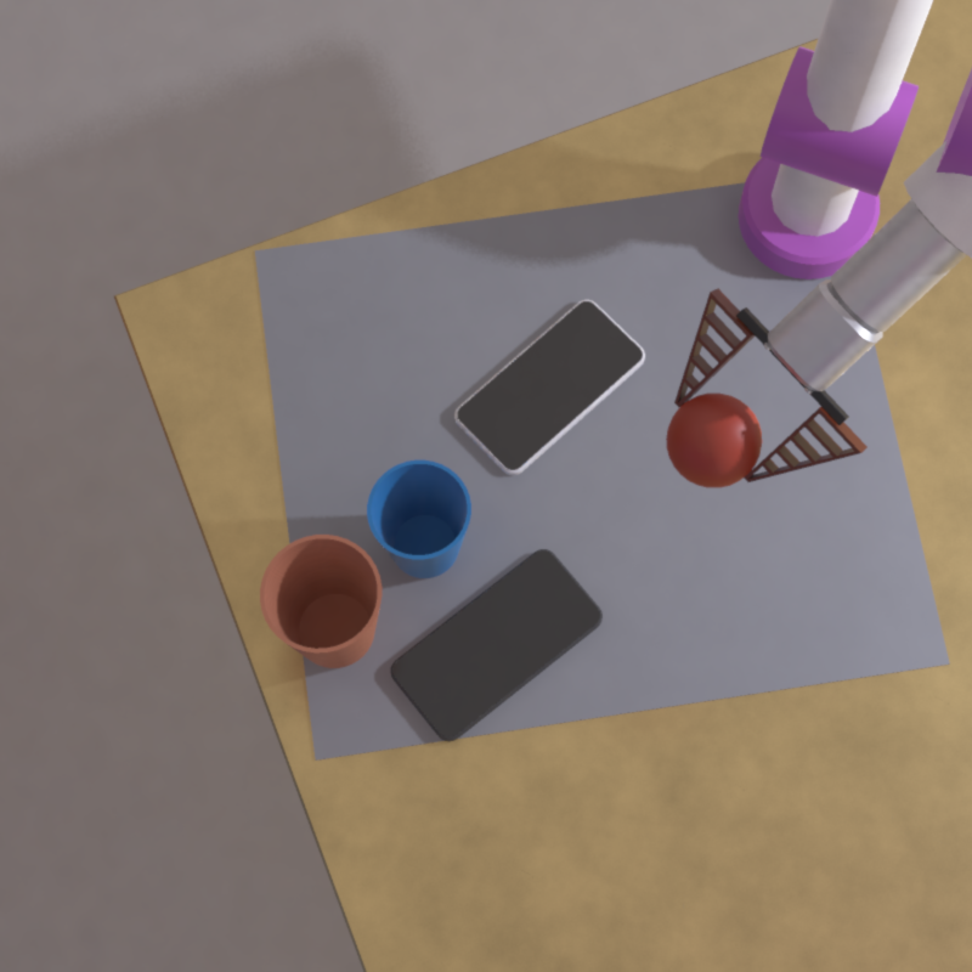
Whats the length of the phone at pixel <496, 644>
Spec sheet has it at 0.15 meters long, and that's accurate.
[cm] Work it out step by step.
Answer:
True span = 15.0 cm (from the question)
No estimate is needed, so the answer is 15.0 cm.
